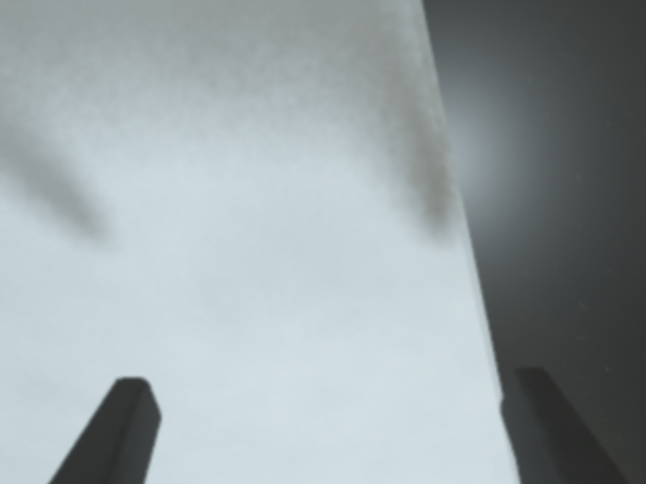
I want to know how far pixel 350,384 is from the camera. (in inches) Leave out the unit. 5.3
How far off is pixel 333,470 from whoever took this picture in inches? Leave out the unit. 6.3
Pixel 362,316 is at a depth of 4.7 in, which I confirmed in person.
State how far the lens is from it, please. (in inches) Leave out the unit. 4.7
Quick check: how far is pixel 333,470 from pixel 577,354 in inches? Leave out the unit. 45.8
